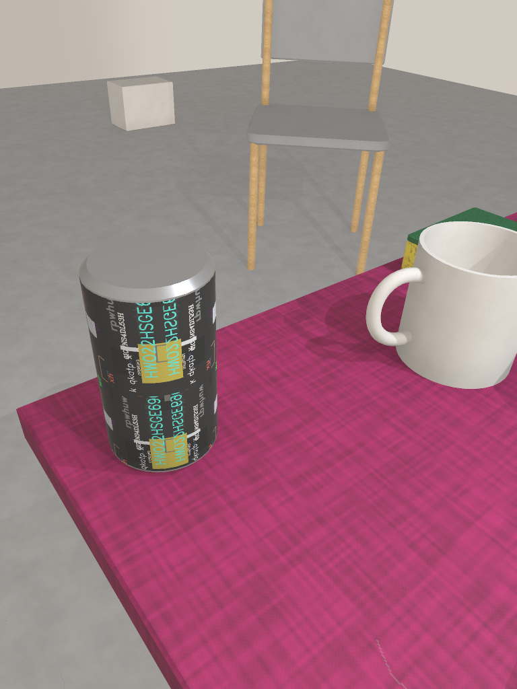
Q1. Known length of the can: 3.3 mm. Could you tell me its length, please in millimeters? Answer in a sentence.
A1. I think there's been a mix-up: it looks like 132 mm, not 3.3 mm.

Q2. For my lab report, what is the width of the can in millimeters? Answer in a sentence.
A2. I'd put it at 62 mm.

